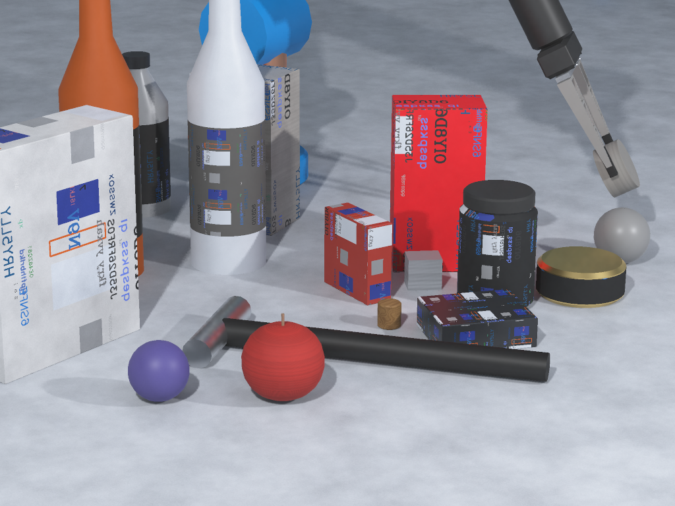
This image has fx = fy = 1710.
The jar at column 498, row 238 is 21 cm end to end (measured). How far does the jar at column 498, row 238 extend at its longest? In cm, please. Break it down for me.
Real size = 21.0 cm (as stated)
No estimate is needed, so the answer is 21.0 cm.
